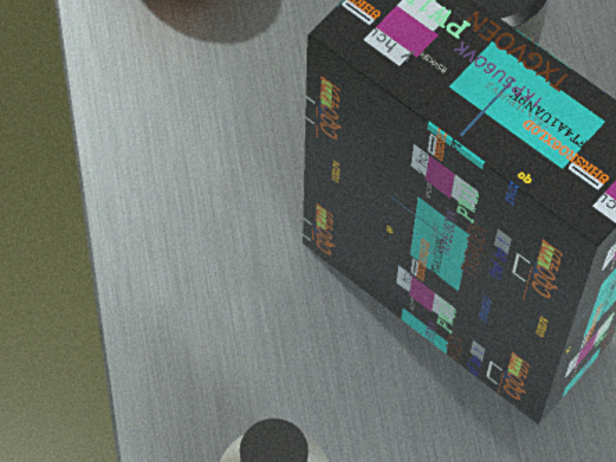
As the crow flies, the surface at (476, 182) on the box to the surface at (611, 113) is 2.5 inches.
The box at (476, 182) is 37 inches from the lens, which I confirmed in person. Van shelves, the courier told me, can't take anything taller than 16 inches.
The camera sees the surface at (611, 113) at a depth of 36.7 inches.
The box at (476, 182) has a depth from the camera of 37 inches.
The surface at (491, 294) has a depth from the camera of 40.2 inches.
